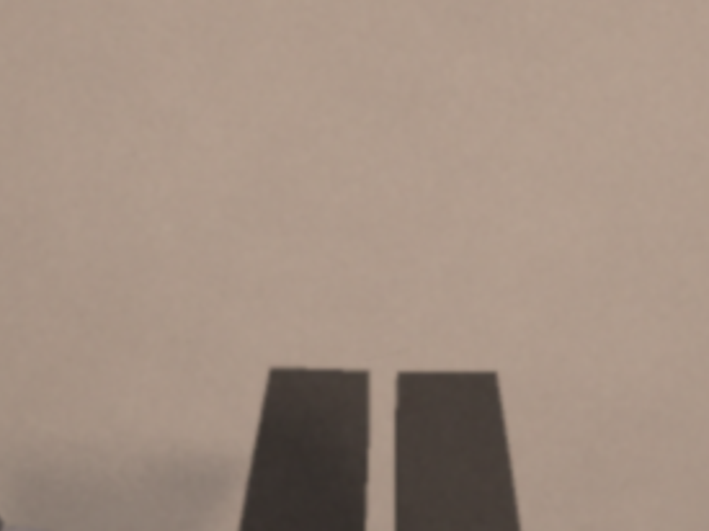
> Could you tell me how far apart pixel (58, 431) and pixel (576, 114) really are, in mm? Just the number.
228
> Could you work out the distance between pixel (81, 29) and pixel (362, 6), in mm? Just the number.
67
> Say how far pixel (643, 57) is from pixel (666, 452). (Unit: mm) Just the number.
167
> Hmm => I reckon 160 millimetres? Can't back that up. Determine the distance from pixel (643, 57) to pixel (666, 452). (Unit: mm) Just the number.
167
